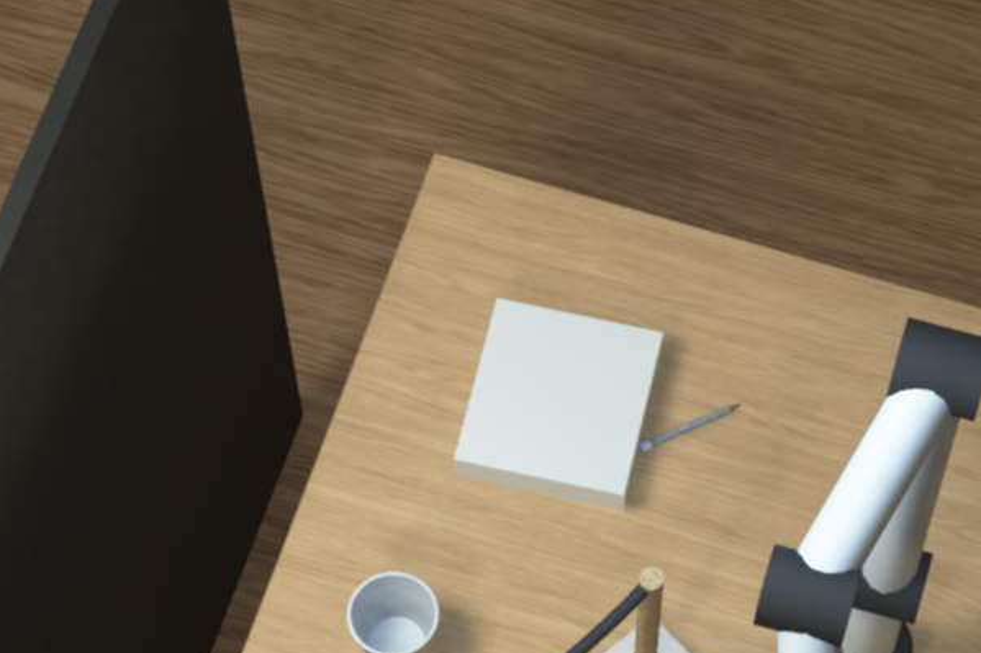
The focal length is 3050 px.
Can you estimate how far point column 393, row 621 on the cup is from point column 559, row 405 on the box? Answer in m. 0.26 metres
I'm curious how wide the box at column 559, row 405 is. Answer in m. 0.16 metres
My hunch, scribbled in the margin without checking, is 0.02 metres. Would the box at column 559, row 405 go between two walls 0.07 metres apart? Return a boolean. false
